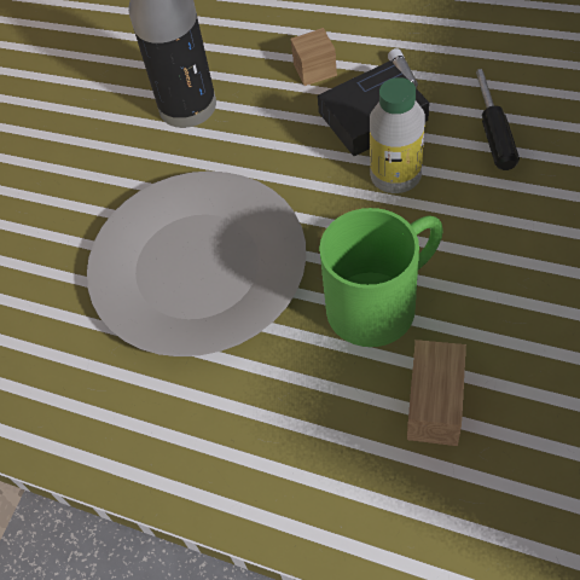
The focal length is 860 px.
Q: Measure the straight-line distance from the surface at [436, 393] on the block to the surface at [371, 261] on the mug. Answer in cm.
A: 14.3 cm
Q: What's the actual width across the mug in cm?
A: 7.4 cm
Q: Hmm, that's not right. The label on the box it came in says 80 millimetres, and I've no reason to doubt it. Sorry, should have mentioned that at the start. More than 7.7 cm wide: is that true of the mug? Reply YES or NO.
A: YES
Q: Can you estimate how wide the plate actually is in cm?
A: 21.9 cm
